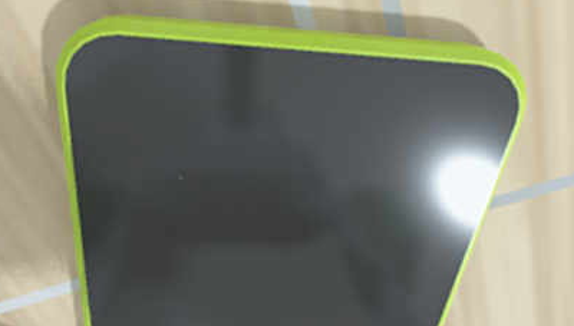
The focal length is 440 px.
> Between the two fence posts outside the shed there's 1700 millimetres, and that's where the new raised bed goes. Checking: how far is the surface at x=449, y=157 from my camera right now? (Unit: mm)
Maybe 75 millimetres.
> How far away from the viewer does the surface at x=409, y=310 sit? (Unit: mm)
Around 89 millimetres.
